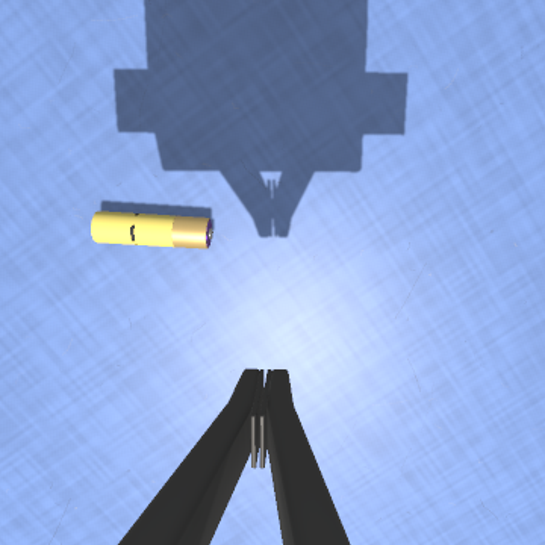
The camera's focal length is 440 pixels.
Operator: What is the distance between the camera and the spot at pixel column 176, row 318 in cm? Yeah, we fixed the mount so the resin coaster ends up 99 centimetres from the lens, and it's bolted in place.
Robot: 22.1cm
